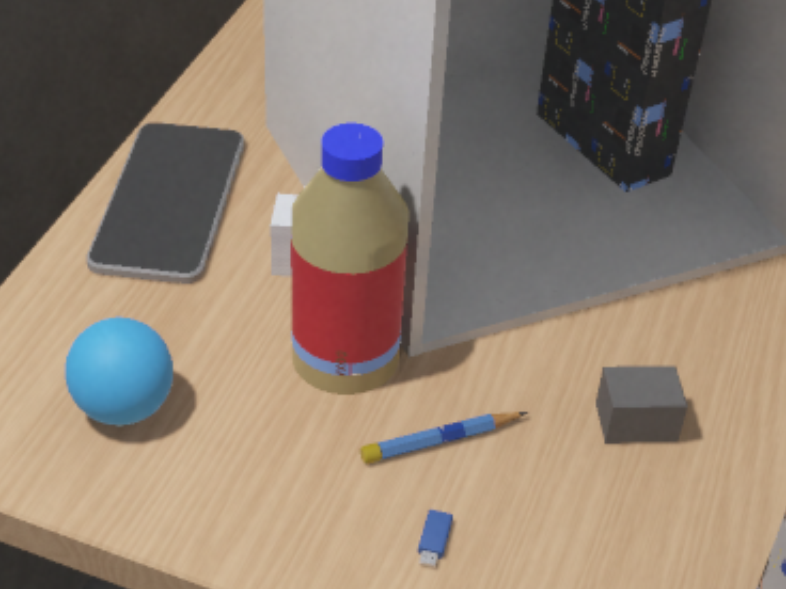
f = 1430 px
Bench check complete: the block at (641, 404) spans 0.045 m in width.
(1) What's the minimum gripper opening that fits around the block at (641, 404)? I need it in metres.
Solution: 0.045 m.
